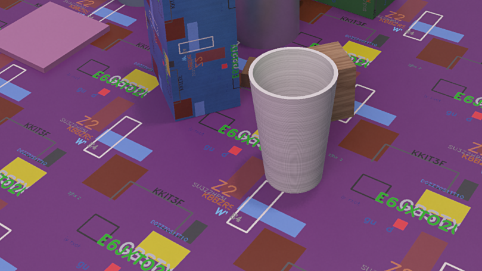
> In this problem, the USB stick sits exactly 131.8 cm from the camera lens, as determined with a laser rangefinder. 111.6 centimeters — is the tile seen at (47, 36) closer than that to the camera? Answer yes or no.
yes
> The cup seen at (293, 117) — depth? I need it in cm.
58.3 centimeters.
